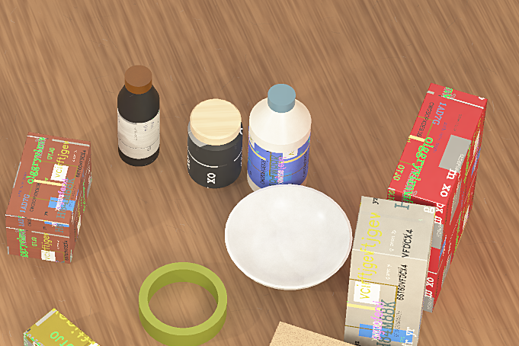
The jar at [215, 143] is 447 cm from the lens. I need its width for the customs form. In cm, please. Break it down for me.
Depth = 447.0 cm, as given
Opposite edges: (187, 143), (241, 143)
Size in the image = 241 - 187 = 54 px
Focal length ≈ 3030 px
Actual size = depth · size in the image / focal length = 447.0 · 54 / 3030 = 8.0 cm
